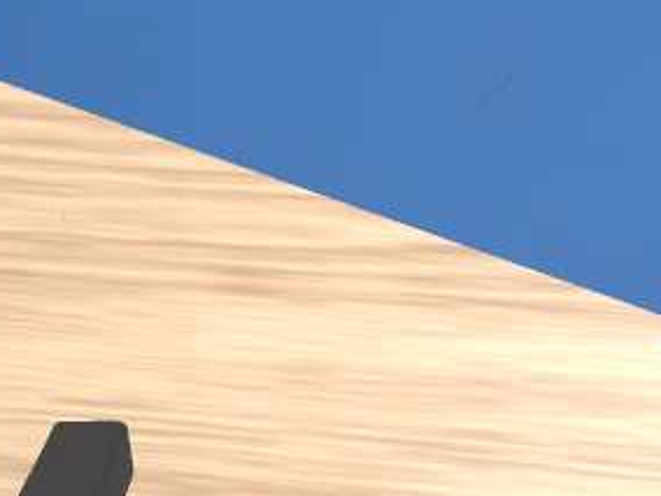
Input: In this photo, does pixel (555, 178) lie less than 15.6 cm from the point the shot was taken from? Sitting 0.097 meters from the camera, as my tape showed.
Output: yes
